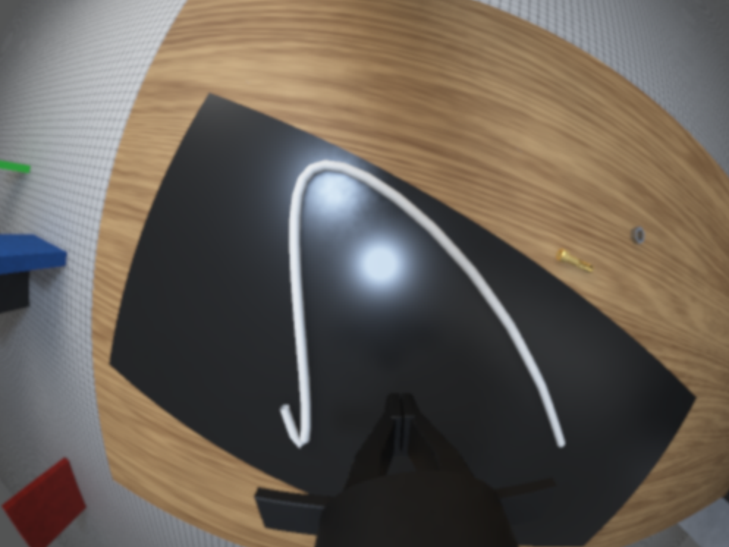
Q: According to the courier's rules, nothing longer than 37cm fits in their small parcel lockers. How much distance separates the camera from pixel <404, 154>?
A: Around 18.5cm
